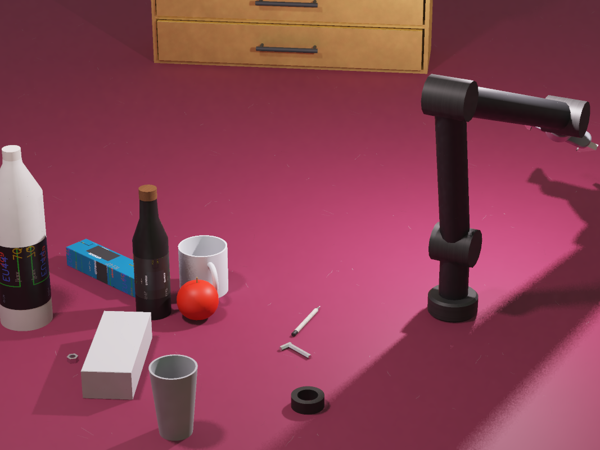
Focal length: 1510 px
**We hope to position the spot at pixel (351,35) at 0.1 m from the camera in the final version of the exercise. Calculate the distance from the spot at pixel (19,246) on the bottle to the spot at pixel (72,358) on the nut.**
0.2 m

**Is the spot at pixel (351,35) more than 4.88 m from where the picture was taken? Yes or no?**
No

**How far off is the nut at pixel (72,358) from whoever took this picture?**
2.43 m

